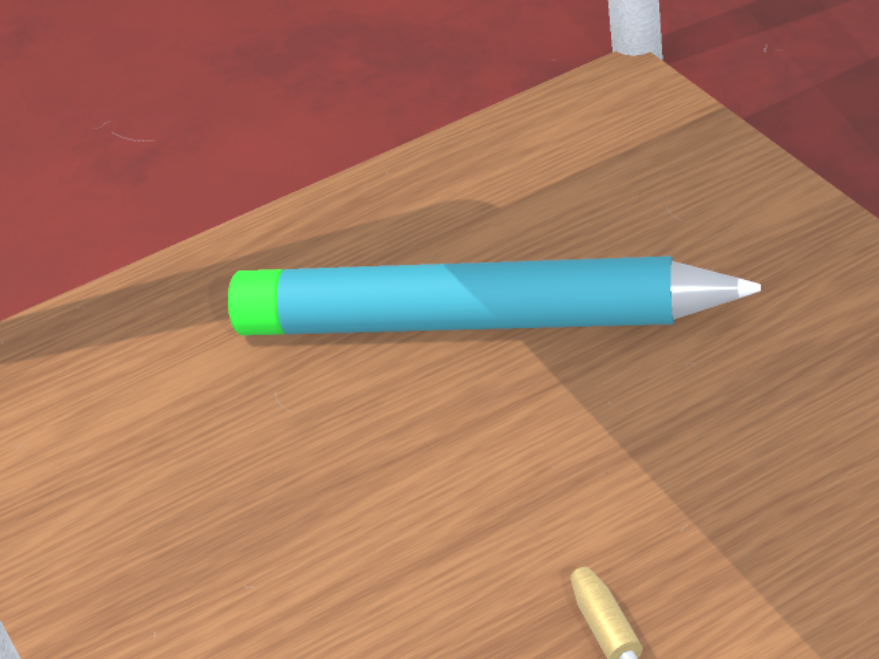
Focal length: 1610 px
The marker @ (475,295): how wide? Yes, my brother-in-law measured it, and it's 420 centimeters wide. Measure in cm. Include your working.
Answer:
420 centimeters can't be right, so I'll go by the picture.
Distance from the camera ≈ 42.5 cm
Opposite edges: (493, 262), (495, 328)
Size in the image = √((495 - 493)² + (328 - 262)²) = 66 px
Physical size = distance from the camera · size in the image / focal length = 42.5 · 66 / 1610 = 1.7 cm
